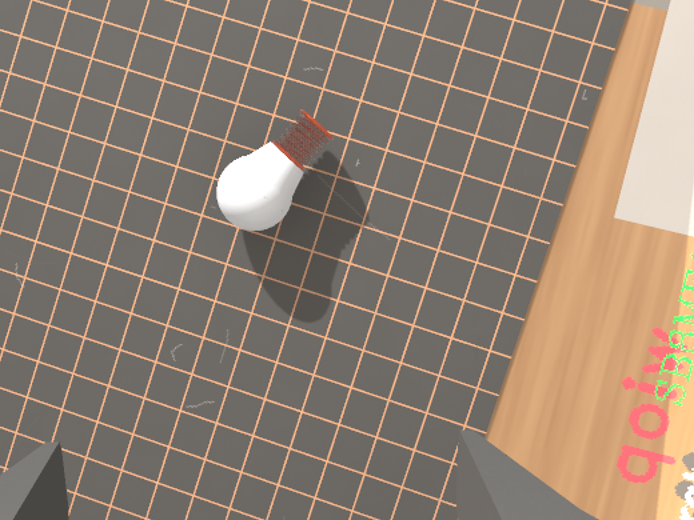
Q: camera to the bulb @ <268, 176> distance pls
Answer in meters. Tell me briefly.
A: The depth is 0.309 m.
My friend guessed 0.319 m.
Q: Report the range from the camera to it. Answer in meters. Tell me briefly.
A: It's about 0.309 m away.
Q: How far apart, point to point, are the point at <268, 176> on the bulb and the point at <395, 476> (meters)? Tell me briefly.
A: Looks like 0.128 m.
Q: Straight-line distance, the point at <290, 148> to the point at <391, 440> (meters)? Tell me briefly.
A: They're about 0.121 m apart.
